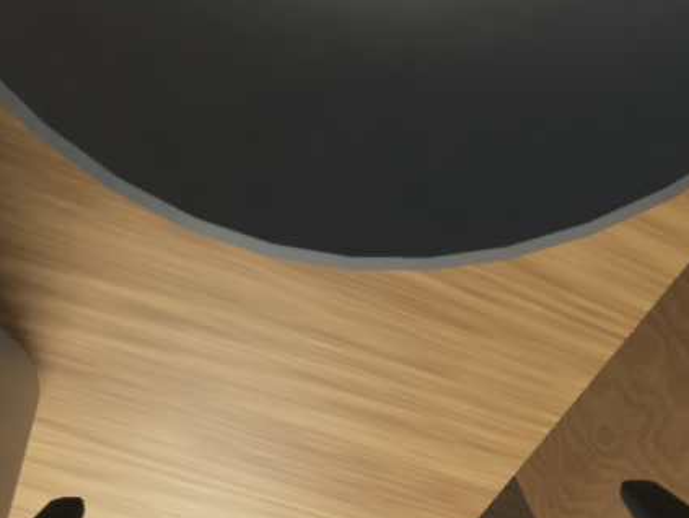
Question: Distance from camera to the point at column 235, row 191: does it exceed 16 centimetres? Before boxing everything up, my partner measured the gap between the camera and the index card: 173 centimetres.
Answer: no

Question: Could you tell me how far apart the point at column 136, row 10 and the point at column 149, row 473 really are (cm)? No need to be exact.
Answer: 14 centimetres

